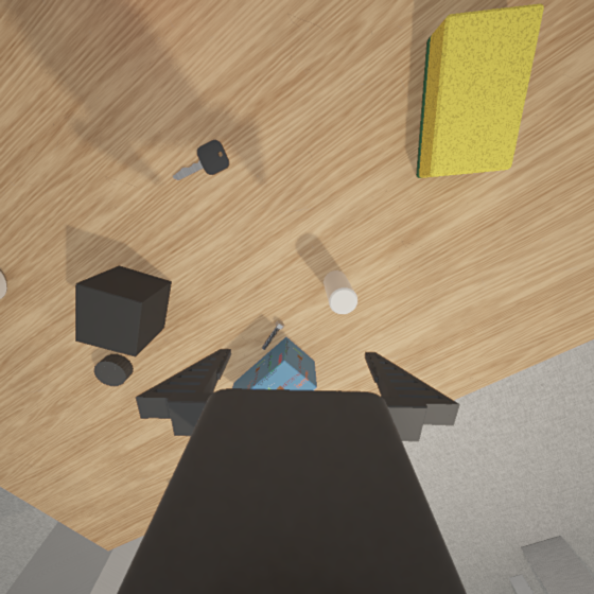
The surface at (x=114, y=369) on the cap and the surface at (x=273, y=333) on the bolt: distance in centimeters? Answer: 19.5 cm
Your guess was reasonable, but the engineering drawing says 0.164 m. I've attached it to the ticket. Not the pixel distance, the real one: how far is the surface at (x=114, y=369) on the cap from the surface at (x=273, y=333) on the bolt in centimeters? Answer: 16.4 cm
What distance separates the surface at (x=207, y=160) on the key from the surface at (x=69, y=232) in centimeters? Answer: 13.7 cm
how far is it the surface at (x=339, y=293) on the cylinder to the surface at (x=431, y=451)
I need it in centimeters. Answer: 135.3 cm
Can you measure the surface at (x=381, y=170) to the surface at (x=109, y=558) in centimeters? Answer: 119.3 cm
